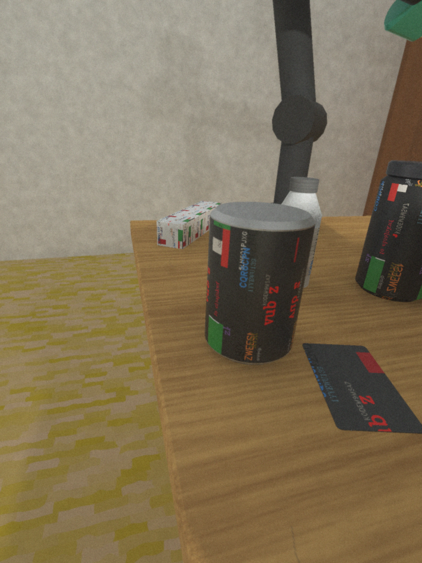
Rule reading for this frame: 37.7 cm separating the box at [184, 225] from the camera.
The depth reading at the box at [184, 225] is 37.7 cm.
